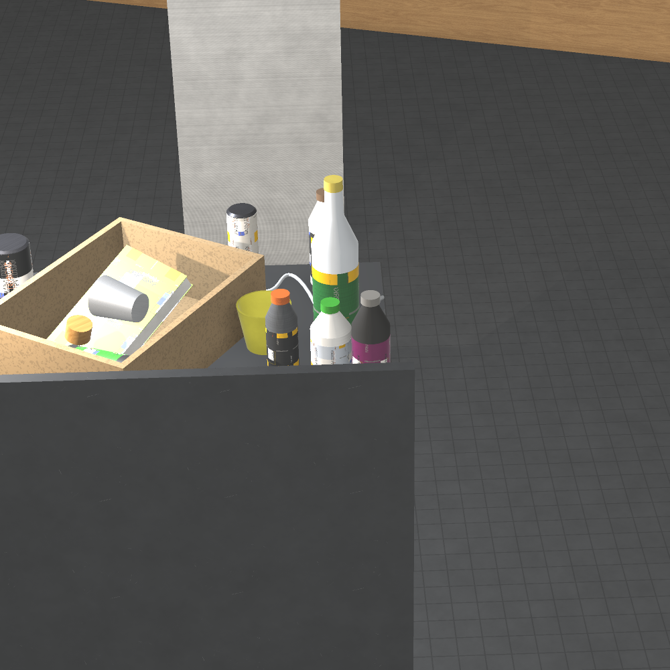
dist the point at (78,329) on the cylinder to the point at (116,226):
1.1 feet
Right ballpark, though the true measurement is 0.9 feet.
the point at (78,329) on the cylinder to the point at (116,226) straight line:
0.9 feet
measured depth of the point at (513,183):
13.4 feet
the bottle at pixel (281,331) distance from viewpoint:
7.3 feet
